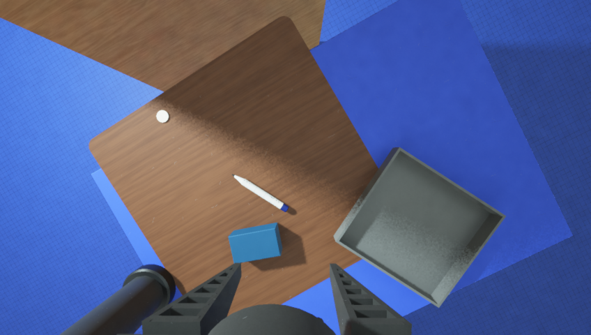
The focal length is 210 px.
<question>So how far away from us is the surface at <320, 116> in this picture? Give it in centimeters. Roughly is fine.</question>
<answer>About 38 centimeters.</answer>
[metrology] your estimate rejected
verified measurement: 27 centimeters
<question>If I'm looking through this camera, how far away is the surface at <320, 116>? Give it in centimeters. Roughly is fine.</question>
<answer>27 centimeters.</answer>
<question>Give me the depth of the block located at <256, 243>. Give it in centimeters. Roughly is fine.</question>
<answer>About 26 centimeters.</answer>
